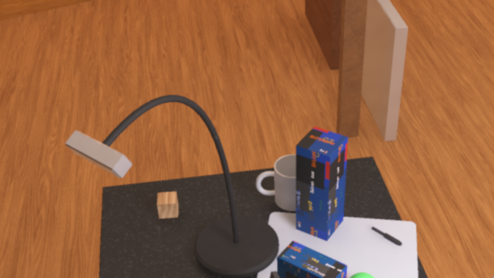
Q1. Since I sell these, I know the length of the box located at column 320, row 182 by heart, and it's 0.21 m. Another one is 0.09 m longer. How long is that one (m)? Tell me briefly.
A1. That would be 0.3 m.

